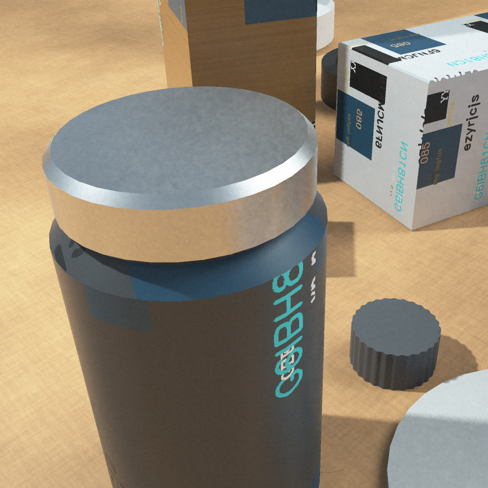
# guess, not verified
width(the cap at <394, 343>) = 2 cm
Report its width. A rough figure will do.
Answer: 3 cm
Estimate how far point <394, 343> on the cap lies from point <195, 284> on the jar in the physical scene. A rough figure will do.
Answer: 12 cm
